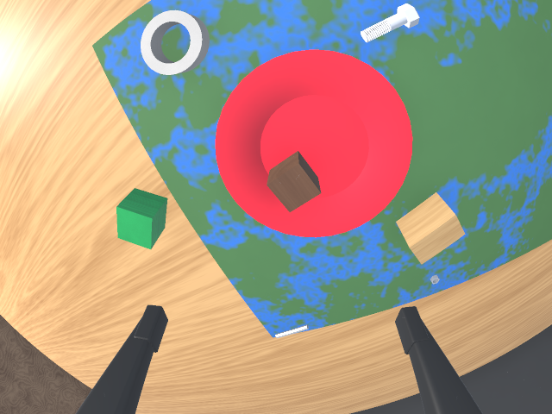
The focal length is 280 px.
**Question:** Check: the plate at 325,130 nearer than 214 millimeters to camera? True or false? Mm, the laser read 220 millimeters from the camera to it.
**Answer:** false

